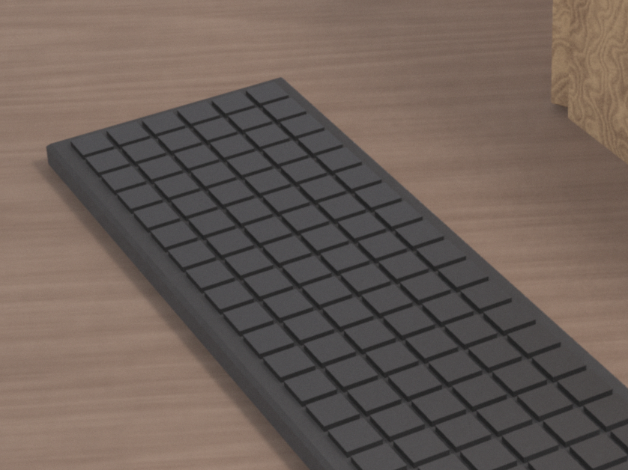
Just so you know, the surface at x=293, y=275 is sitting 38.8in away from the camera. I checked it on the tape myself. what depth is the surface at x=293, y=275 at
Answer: 38.8in, as you mentioned.
